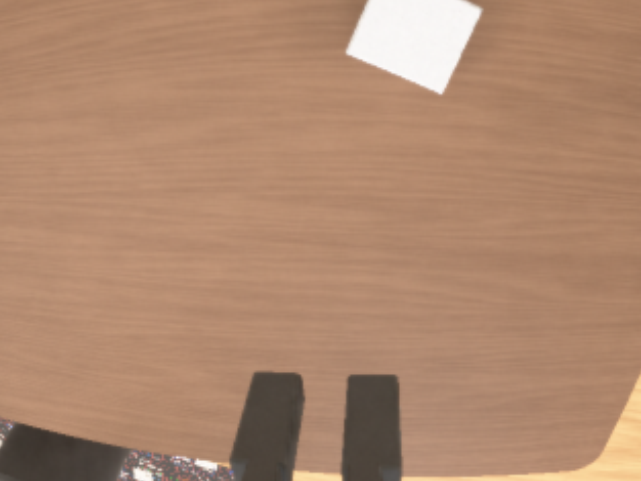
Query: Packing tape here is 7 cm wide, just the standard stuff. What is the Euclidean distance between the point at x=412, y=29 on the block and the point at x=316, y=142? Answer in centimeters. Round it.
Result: About 5 cm, straight-line.
